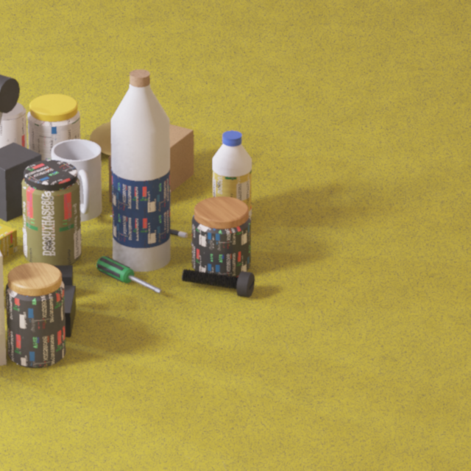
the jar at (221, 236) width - 0.1 m
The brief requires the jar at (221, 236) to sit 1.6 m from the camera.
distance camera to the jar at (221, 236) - 4.6 m
